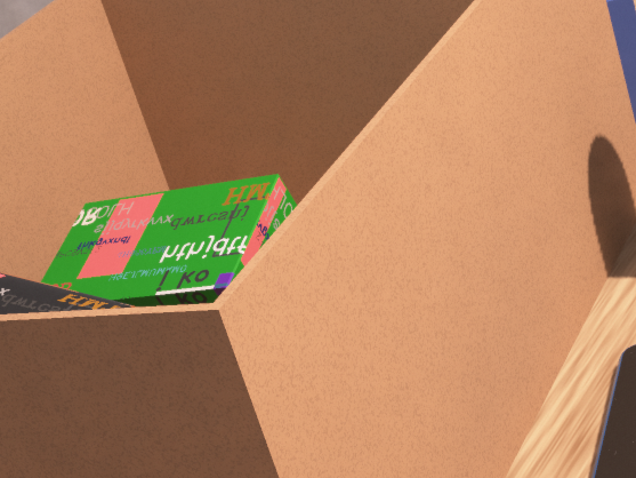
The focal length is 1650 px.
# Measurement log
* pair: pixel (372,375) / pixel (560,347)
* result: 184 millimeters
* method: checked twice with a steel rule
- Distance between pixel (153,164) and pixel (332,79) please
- about 138 millimeters
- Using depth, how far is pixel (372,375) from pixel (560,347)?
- 184 millimeters
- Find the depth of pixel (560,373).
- about 741 millimeters
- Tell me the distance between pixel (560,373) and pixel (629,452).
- about 89 millimeters
